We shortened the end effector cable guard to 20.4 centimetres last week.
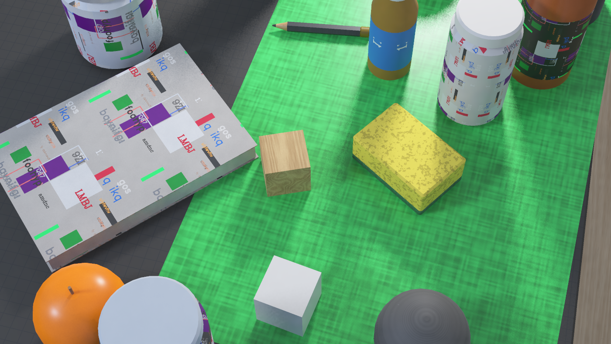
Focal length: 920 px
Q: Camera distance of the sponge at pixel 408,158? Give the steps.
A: True size ≈ 9.1 cm
Edges: (369, 123), (447, 191)
Apparent size = sqrt((447 - 369)^2 + (191 - 123)^2) = 103 px
Distance = focal length * true size / apparent size = 920 * 9.1 / 103 = 81.3 cm
